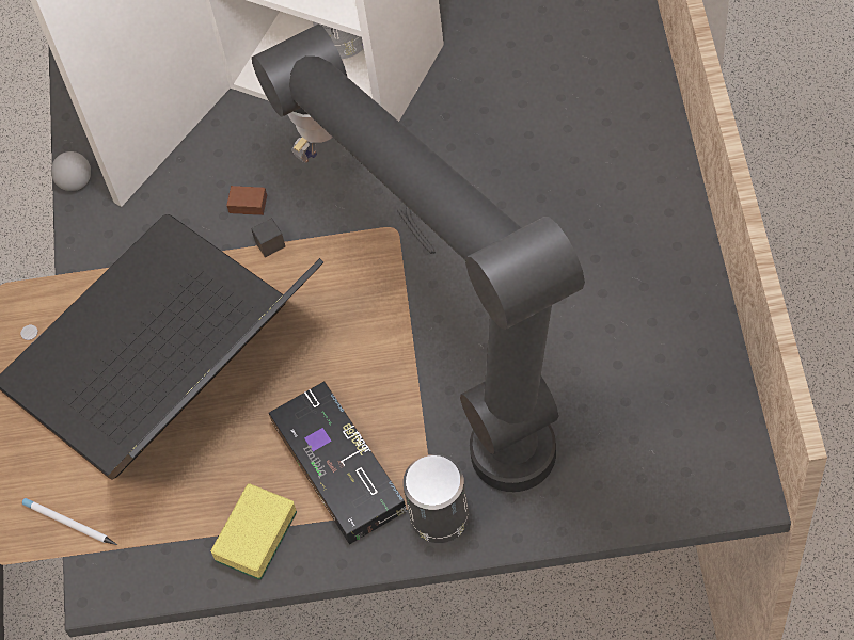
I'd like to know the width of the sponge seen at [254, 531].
0.07m

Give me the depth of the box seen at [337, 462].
2.27m

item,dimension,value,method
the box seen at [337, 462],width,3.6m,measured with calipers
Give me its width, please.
3.6m can't be right. It looks like about 0.09m.

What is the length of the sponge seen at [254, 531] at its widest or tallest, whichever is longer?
0.11m

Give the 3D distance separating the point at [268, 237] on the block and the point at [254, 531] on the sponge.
0.44m

